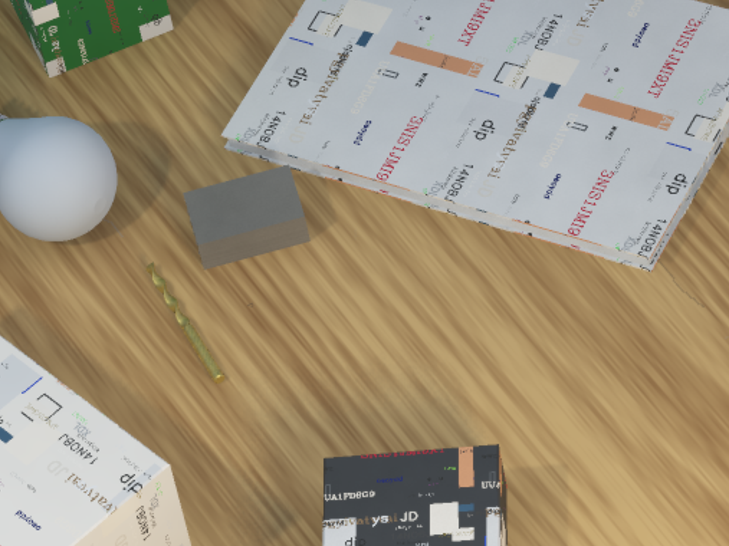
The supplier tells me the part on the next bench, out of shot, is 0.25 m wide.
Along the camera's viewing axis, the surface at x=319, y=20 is 2.49 m out.
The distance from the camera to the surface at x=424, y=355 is 2.38 m.
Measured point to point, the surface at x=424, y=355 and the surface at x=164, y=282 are 0.12 m apart.
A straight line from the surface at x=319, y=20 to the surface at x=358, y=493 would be 0.27 m long.
